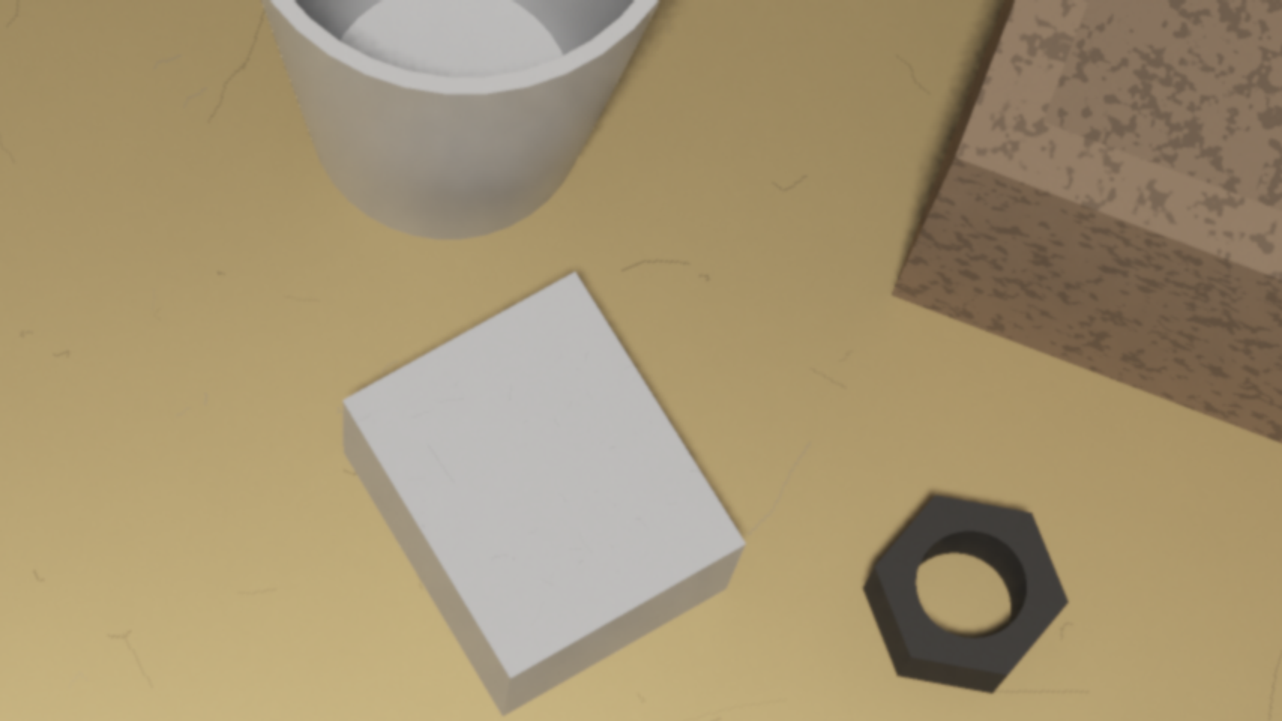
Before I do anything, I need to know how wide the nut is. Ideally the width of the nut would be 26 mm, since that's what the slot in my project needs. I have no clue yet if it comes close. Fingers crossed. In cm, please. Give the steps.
Depth ≈ 64.6 cm
Edges: (896, 674), (1032, 512)
Span in pixels = √((1032 − 896)² + (674 − 512)²) = 212 px
Focal length ≈ 3420 px
Actual span = depth × span in pixels ÷ focal length = 64.6 × 212 ÷ 3420 = 4.0 cm
